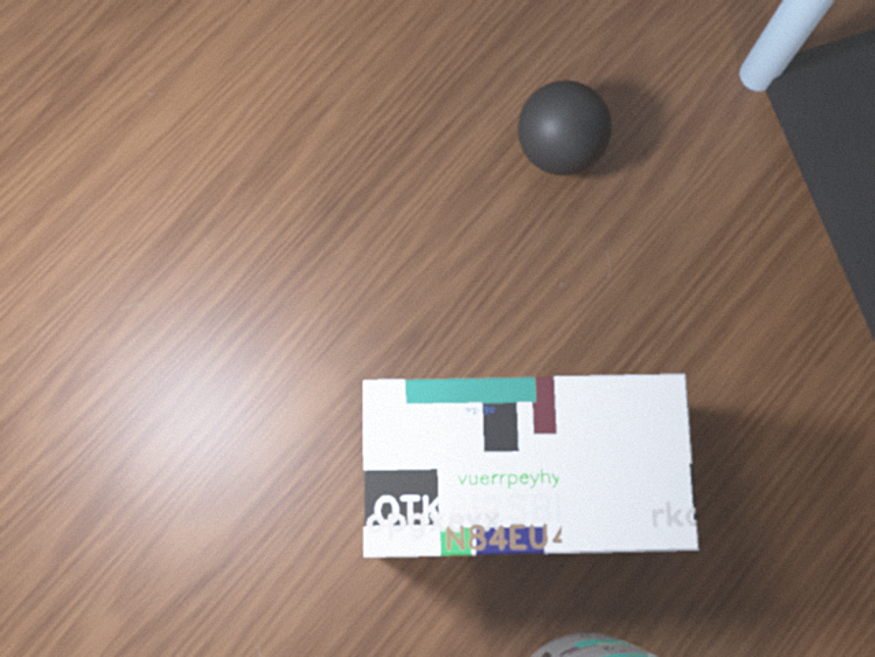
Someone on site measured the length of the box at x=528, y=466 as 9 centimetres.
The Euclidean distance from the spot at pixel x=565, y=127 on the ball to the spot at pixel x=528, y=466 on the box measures 11 centimetres.
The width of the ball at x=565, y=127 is 3 centimetres.
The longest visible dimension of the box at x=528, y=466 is 9 centimetres.
